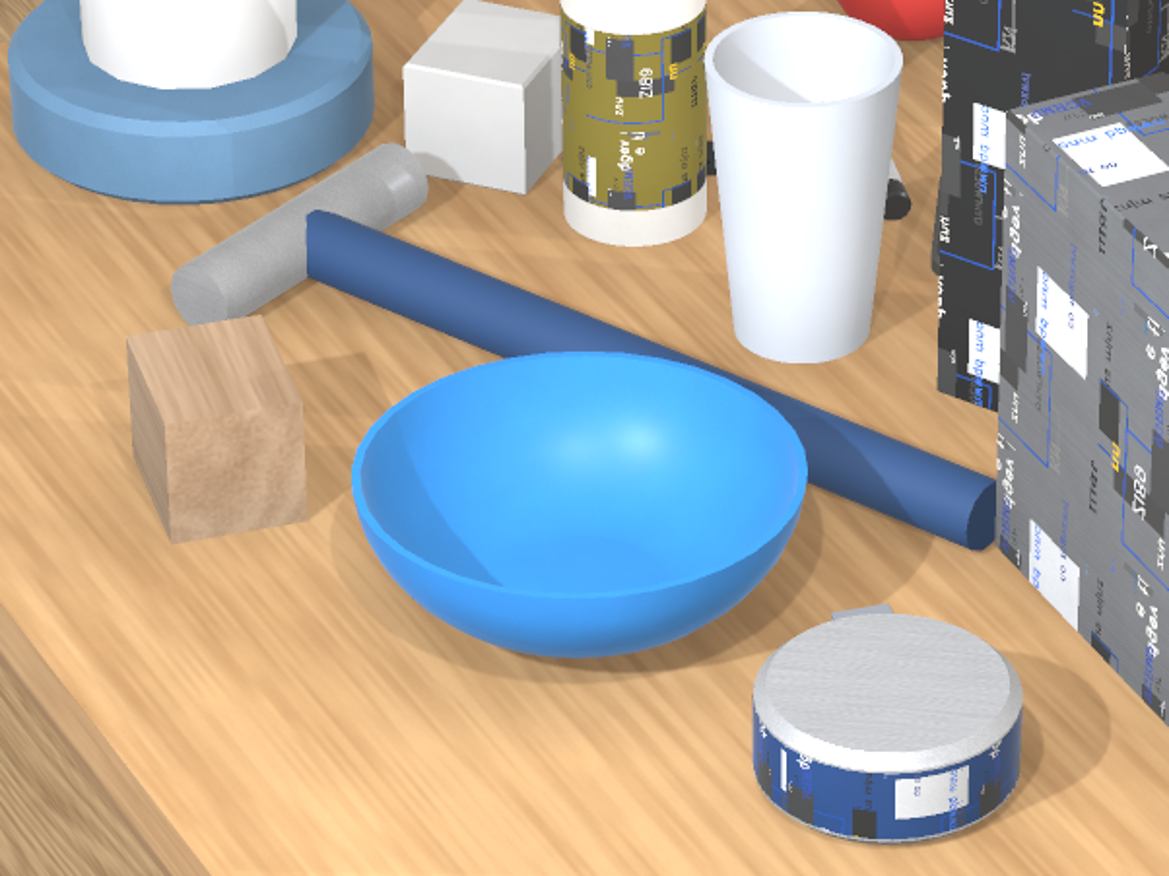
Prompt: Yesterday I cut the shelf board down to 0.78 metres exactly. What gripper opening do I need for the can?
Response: Roughly 0.08 metres.

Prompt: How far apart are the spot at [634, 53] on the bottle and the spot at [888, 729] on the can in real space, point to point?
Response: Roughly 0.37 metres.

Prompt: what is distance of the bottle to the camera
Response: Roughly 2.19 metres.

